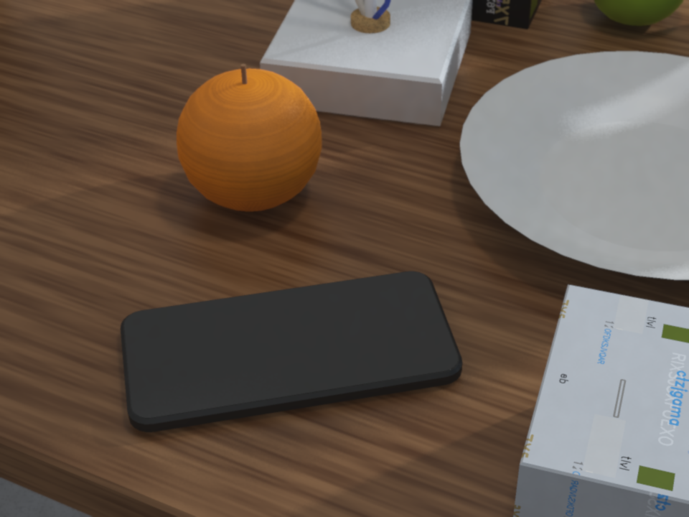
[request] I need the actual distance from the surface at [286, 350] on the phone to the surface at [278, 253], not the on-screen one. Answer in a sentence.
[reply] Measured in 3D, the distance from the surface at [286, 350] on the phone to the surface at [278, 253] is 76 mm.
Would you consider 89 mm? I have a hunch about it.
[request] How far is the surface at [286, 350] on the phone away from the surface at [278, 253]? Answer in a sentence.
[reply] The straight-line distance between the surface at [286, 350] on the phone and the surface at [278, 253] is 76 mm.
